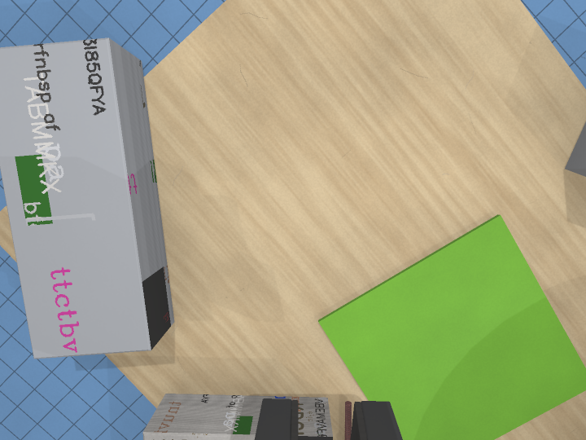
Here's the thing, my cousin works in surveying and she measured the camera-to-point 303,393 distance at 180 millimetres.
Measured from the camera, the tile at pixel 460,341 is 173 millimetres away.
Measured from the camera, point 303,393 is 180 millimetres away.
